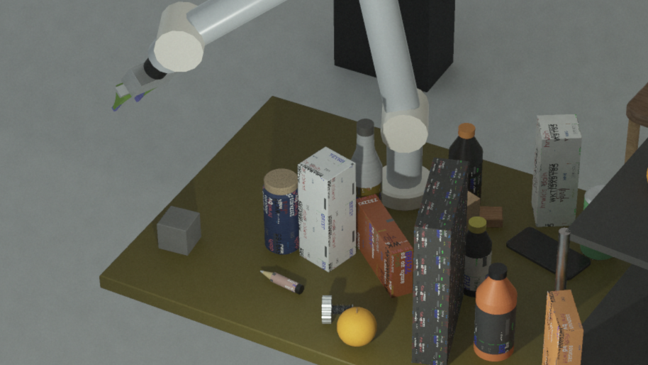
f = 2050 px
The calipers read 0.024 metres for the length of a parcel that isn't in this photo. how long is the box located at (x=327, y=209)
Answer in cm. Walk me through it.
Distance from the camera ~ 353.1 cm
Endpoints: (326, 147), (326, 270)
Apparent span = 270 - 147 = 123 px
True span = distance from the camera * apparent span / focal length = 353.1 * 123 / 2050 = 21.2 cm
